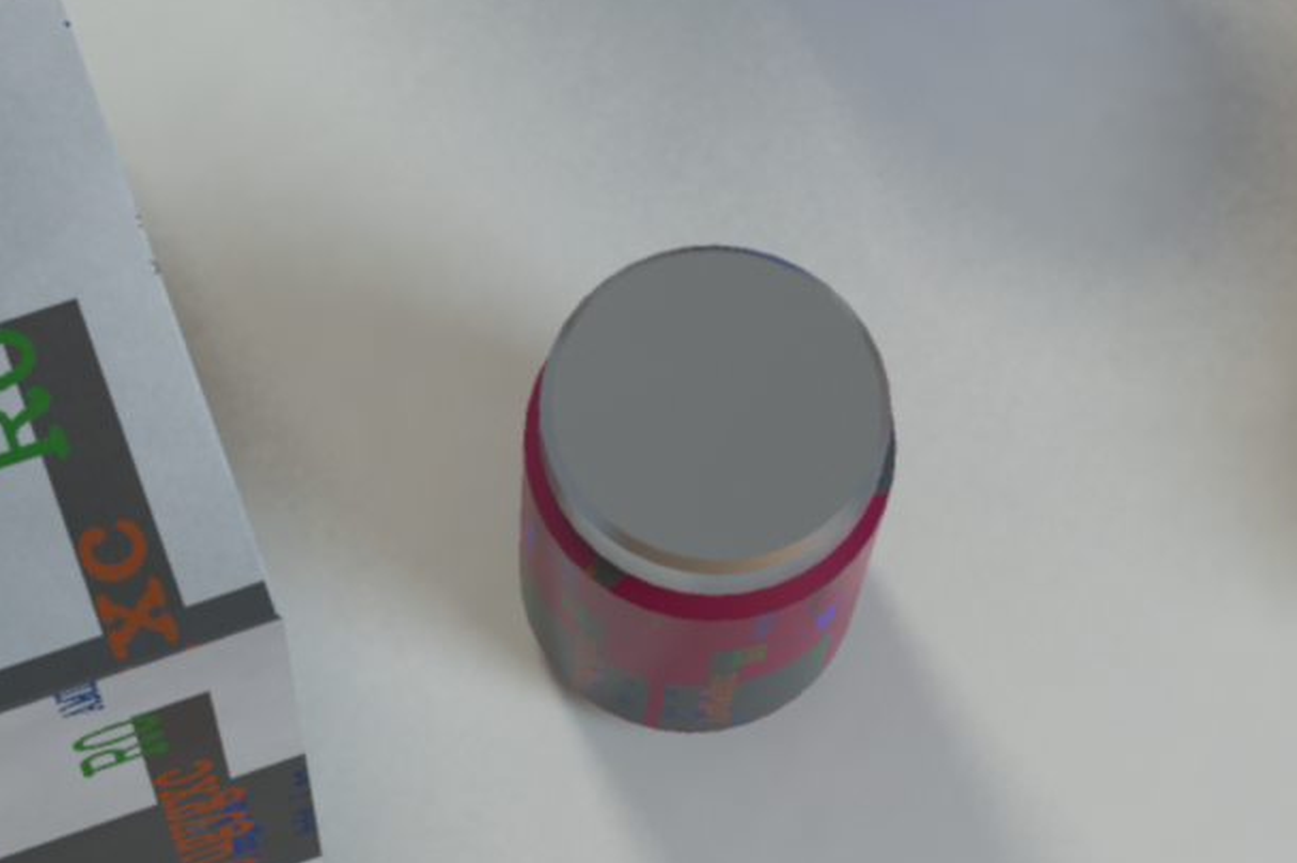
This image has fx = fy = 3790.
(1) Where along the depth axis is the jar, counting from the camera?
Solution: Close to 64.8 cm.
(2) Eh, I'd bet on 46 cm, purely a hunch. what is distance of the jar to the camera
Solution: I'd say 64.8 cm.
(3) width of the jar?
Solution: Somewhere near 6.4 cm.
